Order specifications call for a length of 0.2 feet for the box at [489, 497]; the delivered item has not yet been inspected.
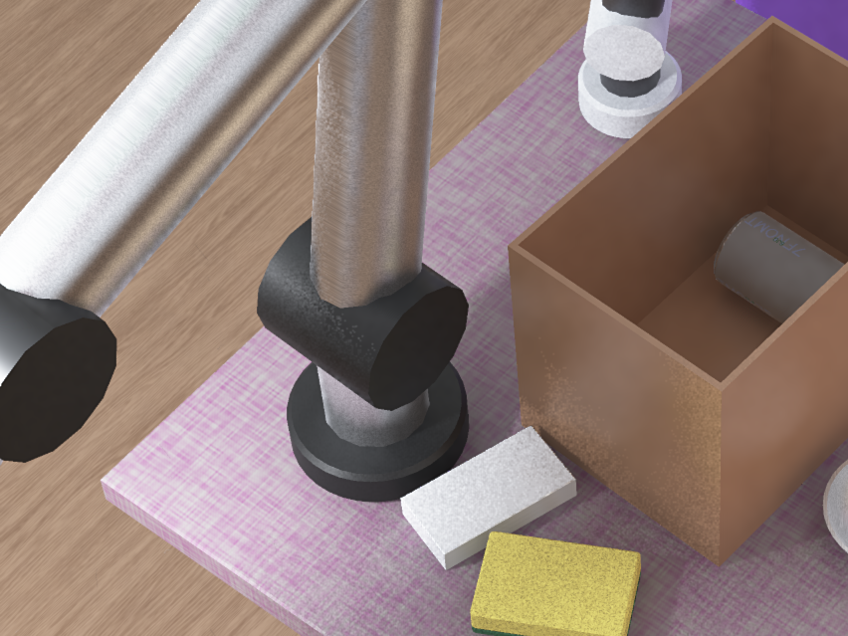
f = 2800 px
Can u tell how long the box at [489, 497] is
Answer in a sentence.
That's around 0.4 feet.
